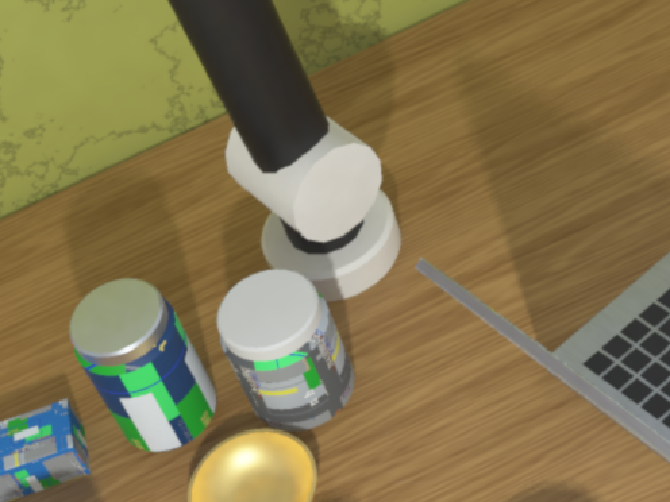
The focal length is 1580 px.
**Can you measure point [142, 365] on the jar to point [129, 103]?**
0.354 metres

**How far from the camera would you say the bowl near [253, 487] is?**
1.152 metres

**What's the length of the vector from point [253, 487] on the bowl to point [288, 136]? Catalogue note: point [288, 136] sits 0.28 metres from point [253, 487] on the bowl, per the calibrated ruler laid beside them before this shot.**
0.28 metres

